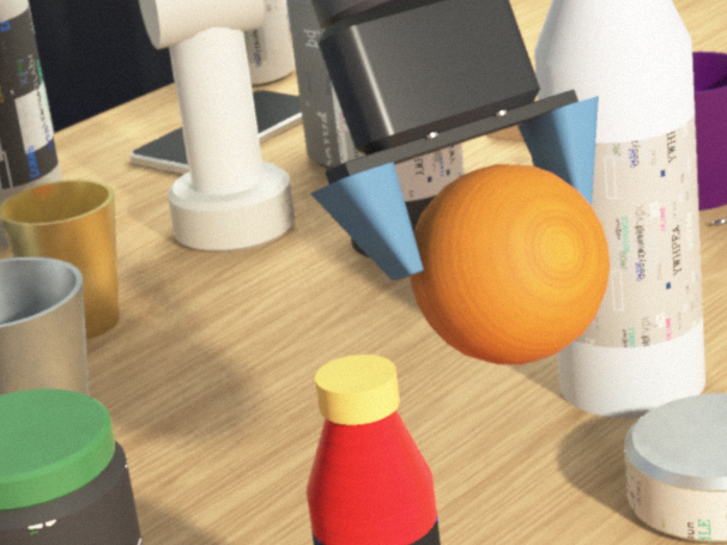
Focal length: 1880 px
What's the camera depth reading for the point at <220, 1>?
It's roughly 114.5 cm from the lens.
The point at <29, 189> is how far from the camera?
About 112.1 cm.
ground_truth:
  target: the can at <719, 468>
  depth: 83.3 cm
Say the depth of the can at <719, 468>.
83.3 cm.
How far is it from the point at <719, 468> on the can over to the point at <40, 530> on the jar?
It comes to 31 cm.
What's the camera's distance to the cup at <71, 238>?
Depth: 107.4 cm.
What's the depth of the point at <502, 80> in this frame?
73.3 cm.
